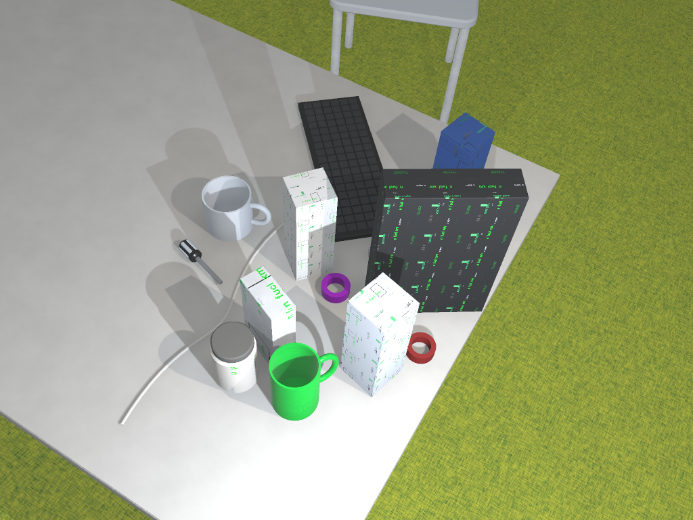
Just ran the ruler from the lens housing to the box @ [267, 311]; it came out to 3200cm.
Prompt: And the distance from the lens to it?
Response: I think there's been a mix-up: it looks like 100.2cm, not 3200cm.

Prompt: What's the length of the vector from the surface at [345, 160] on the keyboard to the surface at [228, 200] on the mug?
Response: It comes to 24.4cm.

